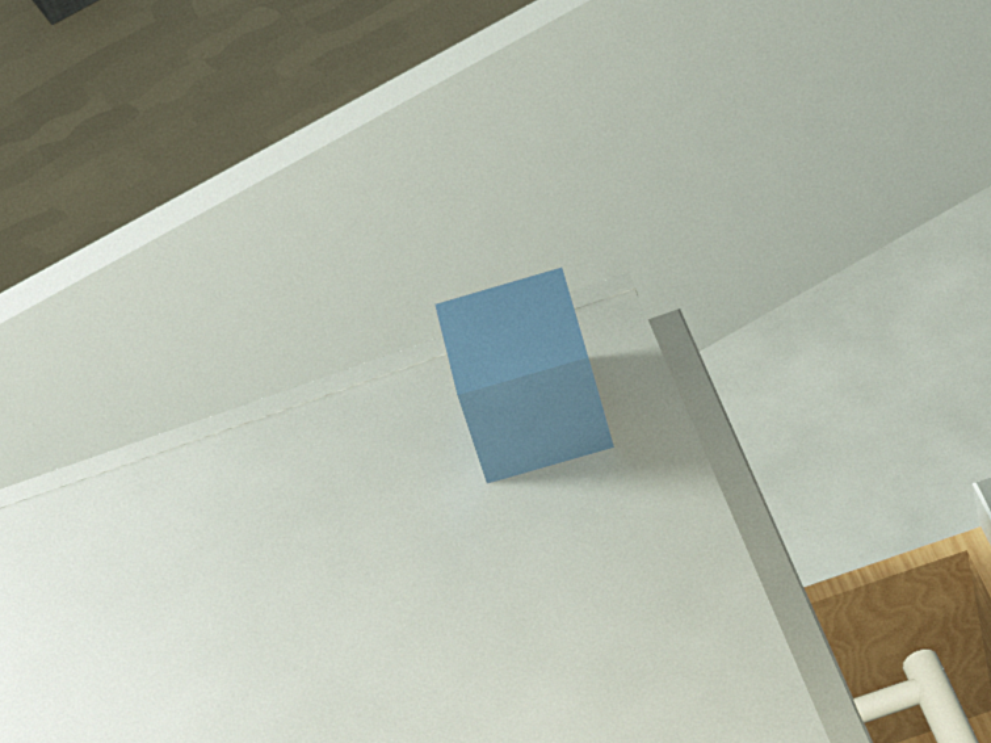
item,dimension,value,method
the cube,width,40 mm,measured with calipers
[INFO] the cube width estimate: 40 mm
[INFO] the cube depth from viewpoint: 943 mm
